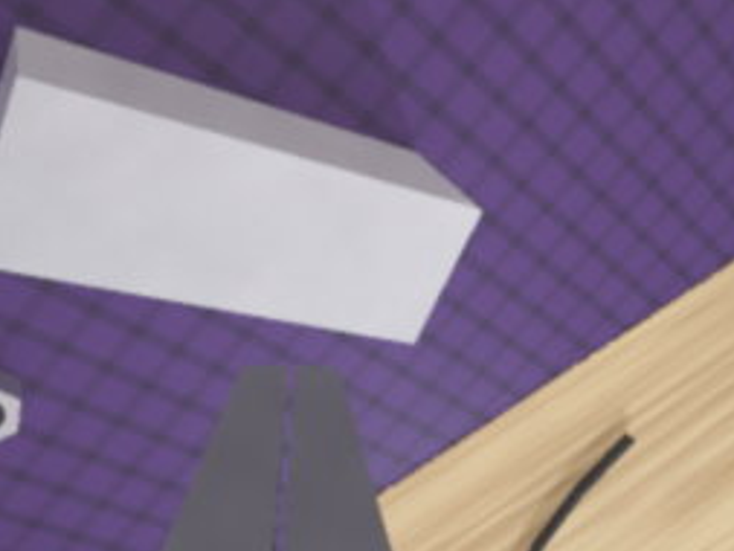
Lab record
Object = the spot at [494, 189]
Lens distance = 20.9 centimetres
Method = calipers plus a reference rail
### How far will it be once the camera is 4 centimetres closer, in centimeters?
16.9

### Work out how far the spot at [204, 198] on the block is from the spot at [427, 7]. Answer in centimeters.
7.2

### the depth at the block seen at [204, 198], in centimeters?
14.2

